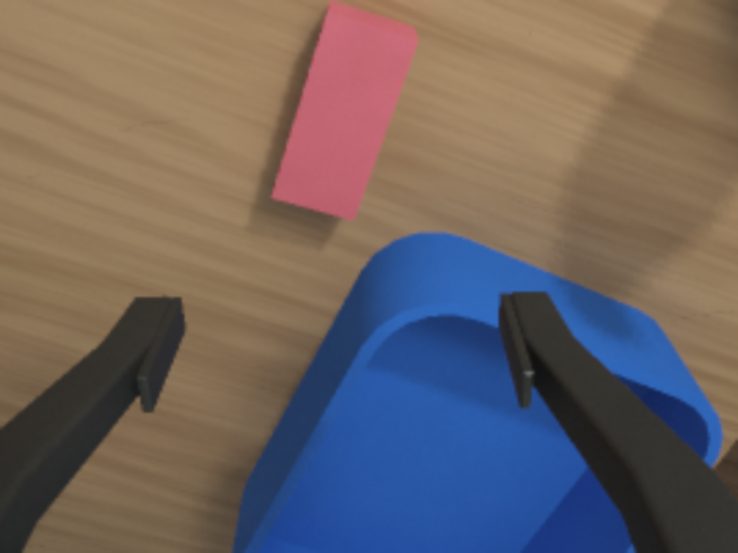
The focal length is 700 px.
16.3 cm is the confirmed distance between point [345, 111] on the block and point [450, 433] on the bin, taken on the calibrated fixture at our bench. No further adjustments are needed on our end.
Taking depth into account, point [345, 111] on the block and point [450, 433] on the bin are 16.3 cm apart.
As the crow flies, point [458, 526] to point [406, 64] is 23.3 cm.
